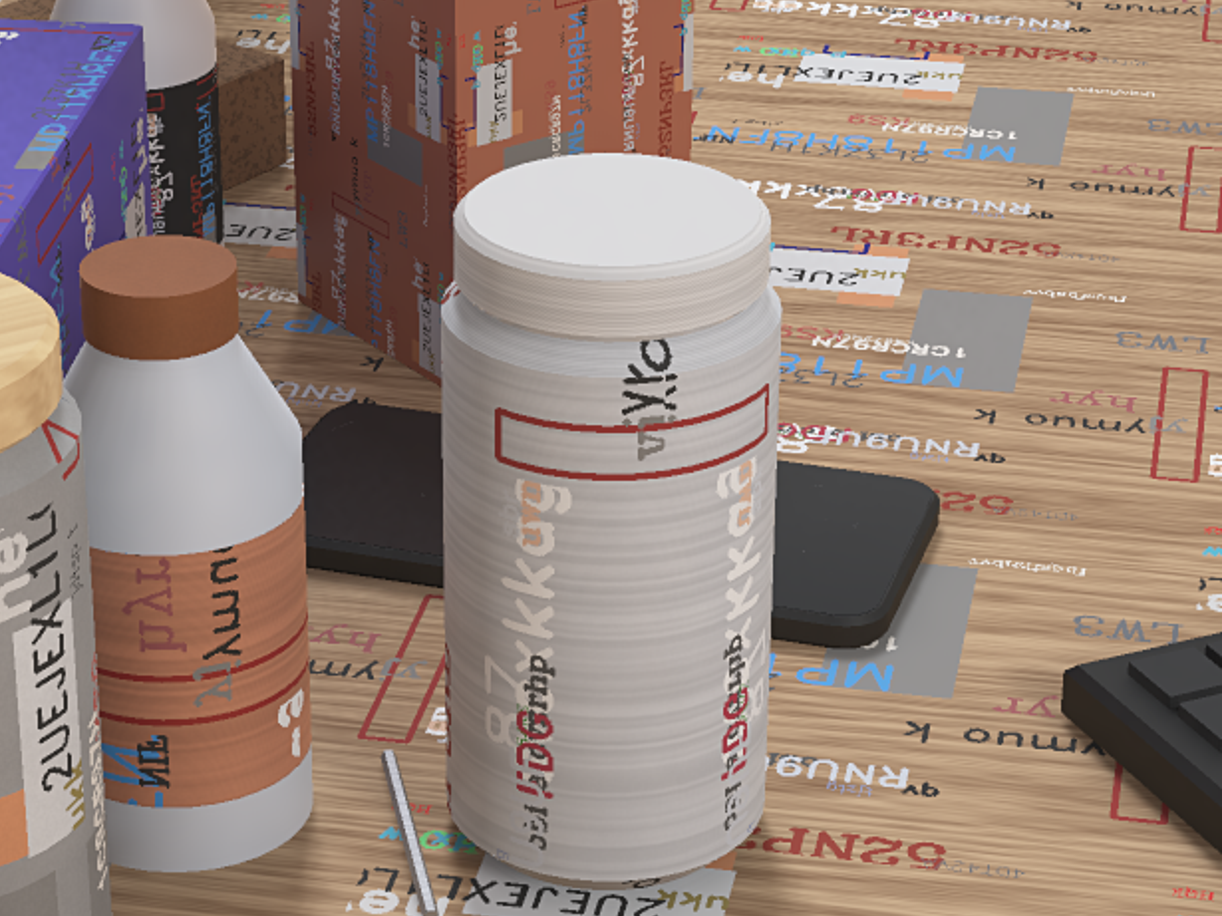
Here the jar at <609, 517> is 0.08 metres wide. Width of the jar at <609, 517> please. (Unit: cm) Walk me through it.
Actual size = 8.0 cm (from the question)
So the width is 8.0 cm.
